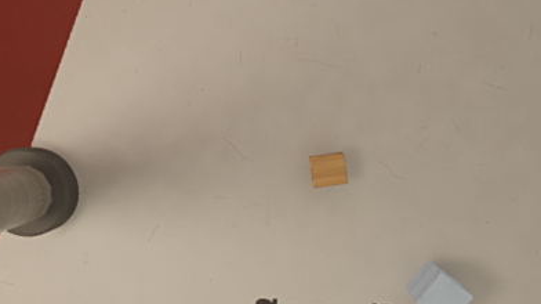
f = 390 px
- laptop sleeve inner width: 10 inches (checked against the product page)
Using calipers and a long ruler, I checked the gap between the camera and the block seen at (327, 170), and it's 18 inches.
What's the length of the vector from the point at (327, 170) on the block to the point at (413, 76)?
~6.1 inches.
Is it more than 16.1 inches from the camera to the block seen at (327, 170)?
Yes.
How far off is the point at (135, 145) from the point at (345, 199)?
~10.7 inches.
